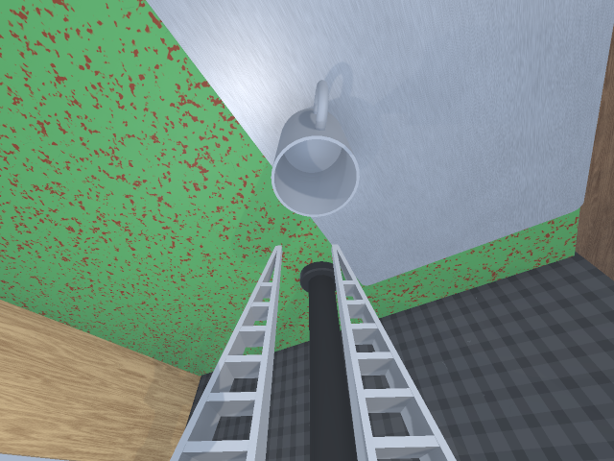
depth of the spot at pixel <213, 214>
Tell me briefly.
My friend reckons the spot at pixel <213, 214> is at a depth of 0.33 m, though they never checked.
Estimated at 0.397 m.
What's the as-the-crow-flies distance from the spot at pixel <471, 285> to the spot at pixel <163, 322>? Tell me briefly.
Somewhere around 0.776 m.
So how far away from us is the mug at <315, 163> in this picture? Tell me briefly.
Depth: 0.336 m.
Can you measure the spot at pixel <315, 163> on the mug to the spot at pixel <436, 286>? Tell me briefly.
Close to 0.415 m.
